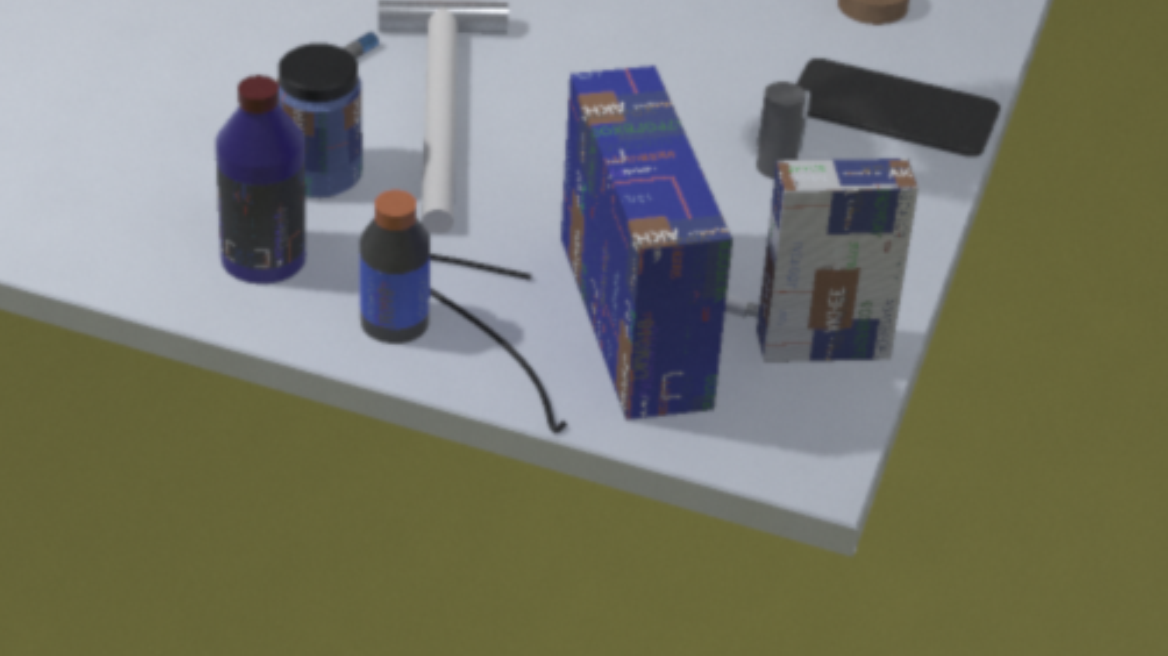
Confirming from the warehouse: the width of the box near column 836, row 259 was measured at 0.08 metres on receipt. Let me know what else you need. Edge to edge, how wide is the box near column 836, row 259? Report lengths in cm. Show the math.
True size = 8.0 cm (from the question)
There's nothing to calculate: the width is 8.0 cm.
